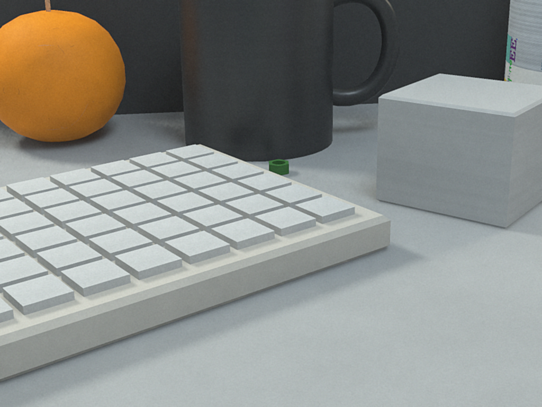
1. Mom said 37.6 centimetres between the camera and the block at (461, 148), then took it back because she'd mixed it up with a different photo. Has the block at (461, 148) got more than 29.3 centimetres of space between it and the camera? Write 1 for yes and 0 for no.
1
